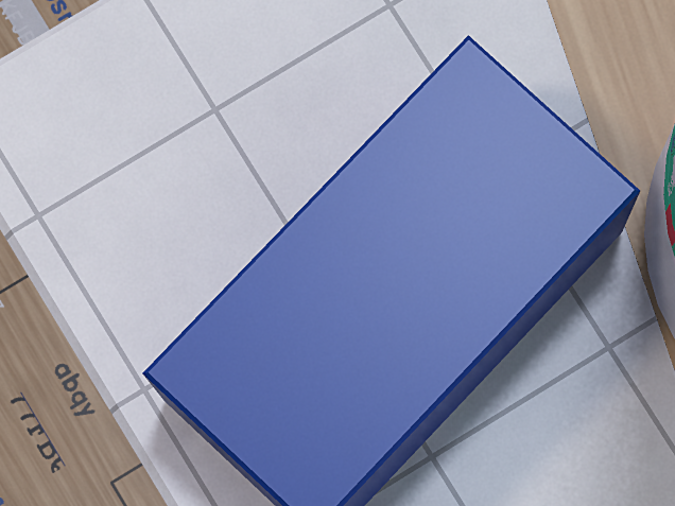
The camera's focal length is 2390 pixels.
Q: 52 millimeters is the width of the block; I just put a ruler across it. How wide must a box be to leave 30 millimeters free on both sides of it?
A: 112 millimeters
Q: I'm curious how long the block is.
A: Approx. 94 millimeters
